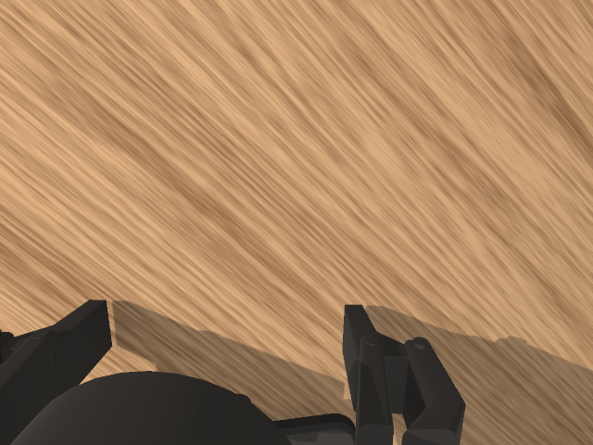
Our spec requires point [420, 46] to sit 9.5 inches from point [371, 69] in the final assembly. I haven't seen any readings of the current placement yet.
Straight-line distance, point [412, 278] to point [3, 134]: 6.4 inches.
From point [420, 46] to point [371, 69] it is 0.7 inches.
